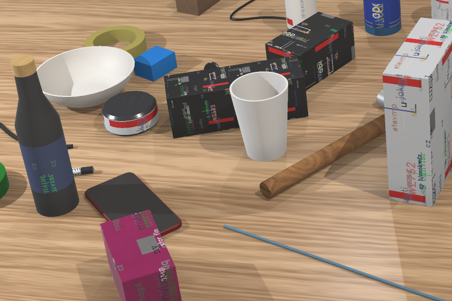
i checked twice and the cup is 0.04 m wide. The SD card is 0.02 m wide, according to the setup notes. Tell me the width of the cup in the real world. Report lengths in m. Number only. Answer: 0.04
